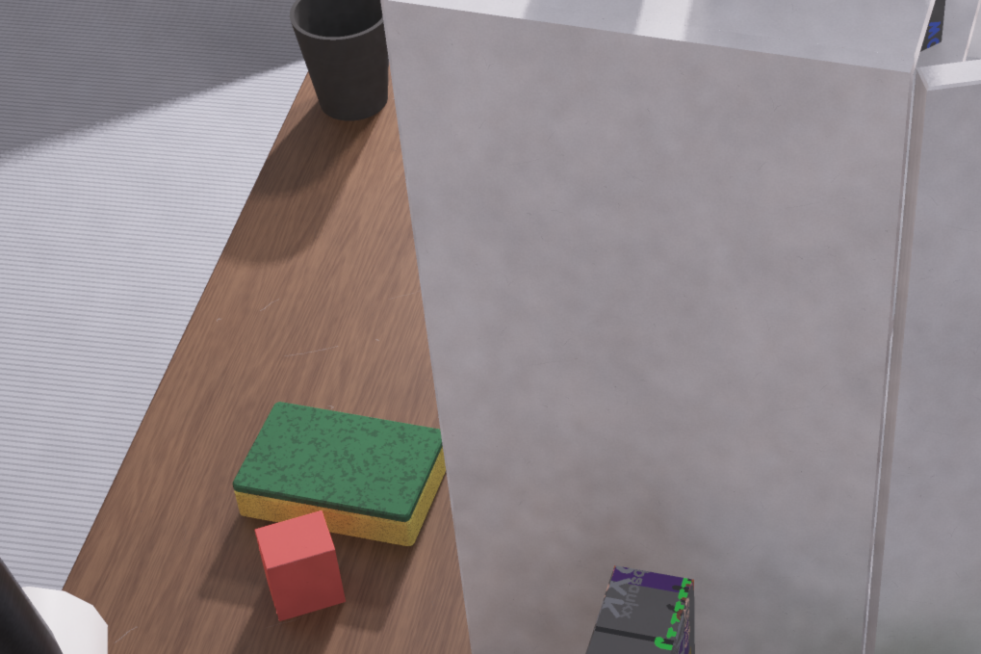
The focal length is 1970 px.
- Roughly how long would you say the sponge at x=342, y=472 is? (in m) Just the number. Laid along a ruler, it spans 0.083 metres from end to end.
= 0.083
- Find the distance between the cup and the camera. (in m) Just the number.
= 1.013
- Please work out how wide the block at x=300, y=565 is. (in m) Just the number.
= 0.028
